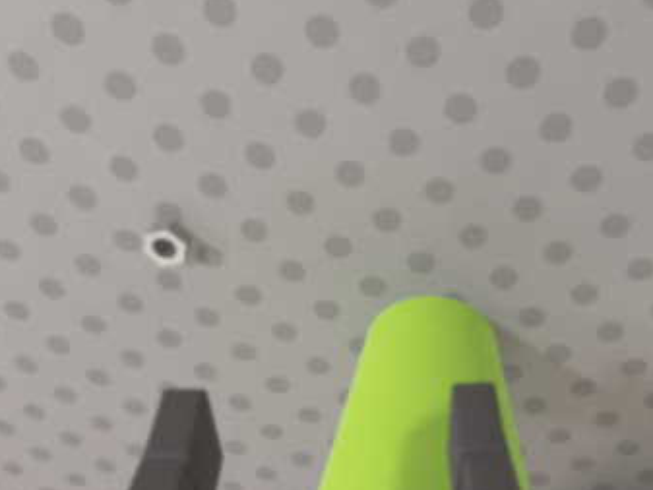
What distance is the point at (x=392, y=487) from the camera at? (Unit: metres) 0.169 m.
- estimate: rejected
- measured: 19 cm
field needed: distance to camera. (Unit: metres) 0.19 m.
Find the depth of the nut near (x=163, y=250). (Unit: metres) 0.271 m.
